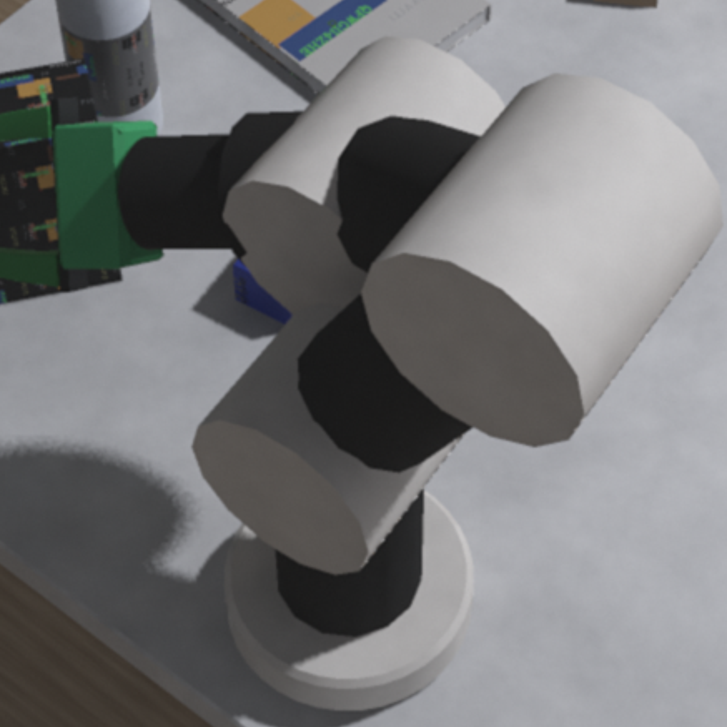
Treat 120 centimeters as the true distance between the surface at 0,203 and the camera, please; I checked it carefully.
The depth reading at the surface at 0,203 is 120 centimeters.
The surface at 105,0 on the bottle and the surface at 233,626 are 35 centimeters apart.
